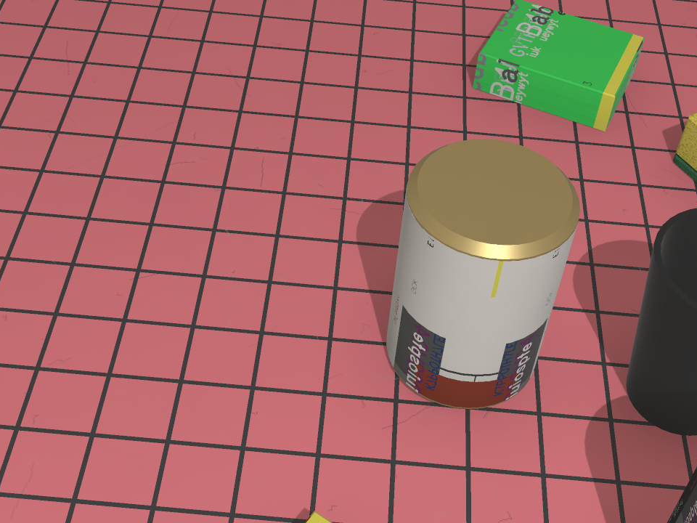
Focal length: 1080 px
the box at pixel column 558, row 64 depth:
0.659 m.
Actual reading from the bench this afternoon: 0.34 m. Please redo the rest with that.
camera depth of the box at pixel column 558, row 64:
0.34 m.
